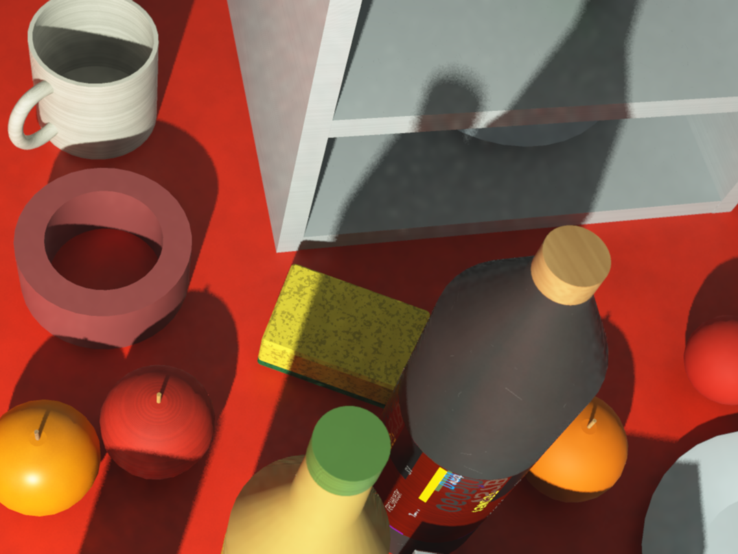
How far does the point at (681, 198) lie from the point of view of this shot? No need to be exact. 0.87 meters
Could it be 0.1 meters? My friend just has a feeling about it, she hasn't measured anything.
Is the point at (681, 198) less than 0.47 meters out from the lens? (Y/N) N
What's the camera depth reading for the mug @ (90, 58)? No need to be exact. 0.84 meters
